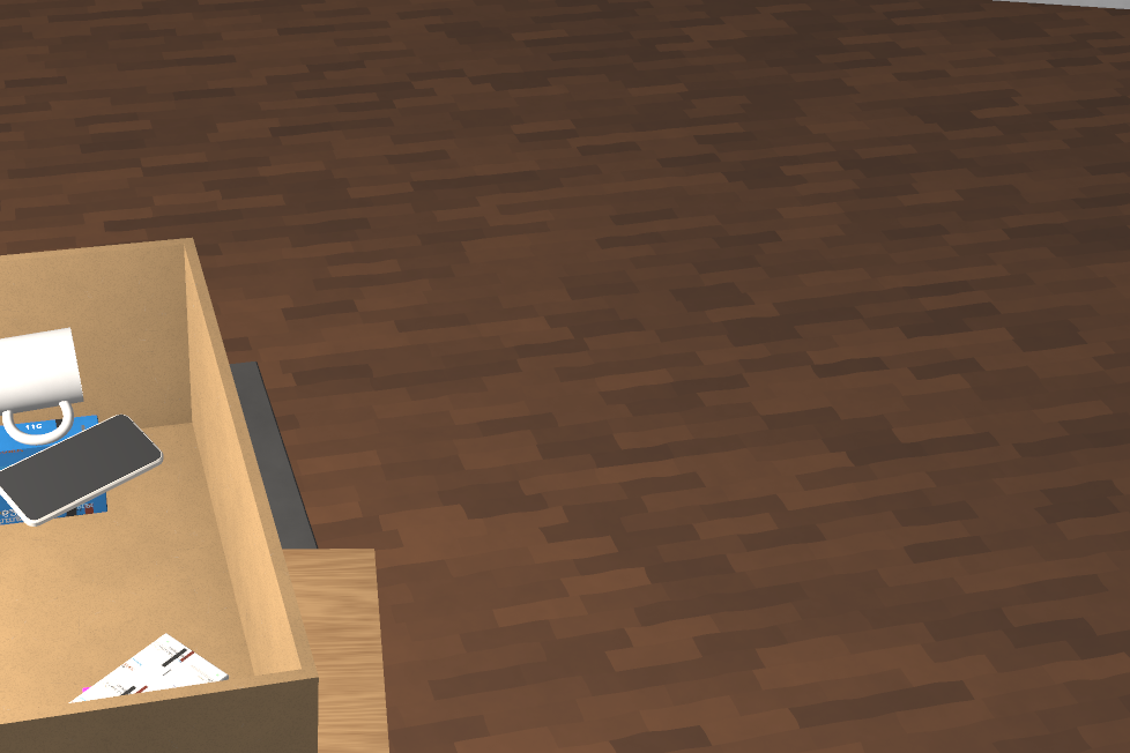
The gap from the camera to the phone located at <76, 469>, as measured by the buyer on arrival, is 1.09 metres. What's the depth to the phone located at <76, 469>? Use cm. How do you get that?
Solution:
Distance ≈ 109.0 cm (from the question)
Answer: 109.0 cm
